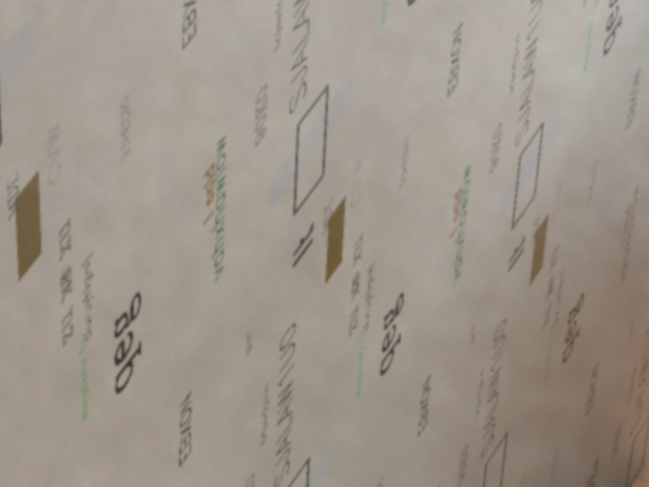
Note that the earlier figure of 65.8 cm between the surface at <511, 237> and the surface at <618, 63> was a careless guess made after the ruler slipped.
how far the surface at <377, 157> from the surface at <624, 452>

Looks like 16.5 cm.

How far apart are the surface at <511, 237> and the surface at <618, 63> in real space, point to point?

It's about 2.7 cm.

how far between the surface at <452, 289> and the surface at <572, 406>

~7.8 cm

